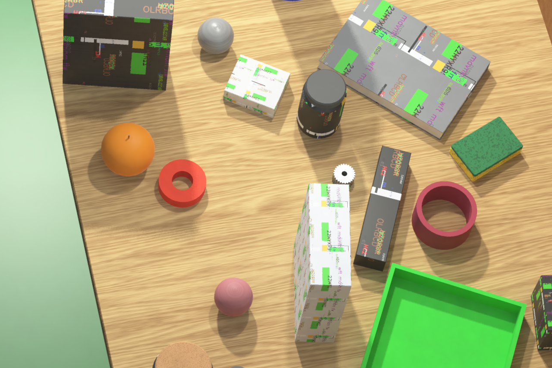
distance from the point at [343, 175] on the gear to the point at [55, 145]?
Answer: about 1.15 metres
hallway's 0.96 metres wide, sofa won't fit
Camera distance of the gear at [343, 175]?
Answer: about 3.32 metres
